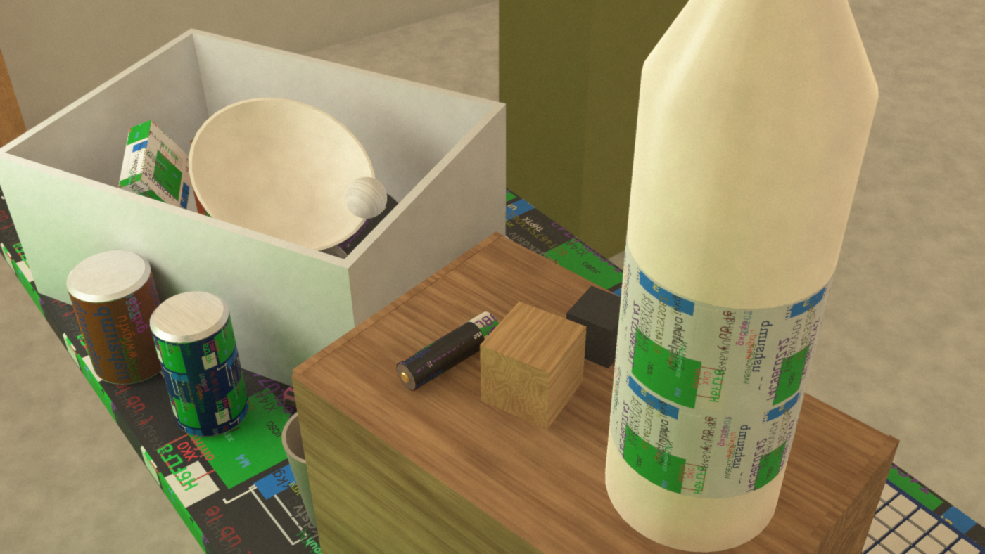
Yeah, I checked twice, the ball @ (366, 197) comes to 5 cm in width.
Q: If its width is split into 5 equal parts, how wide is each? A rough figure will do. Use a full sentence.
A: That comes to 1 cm.
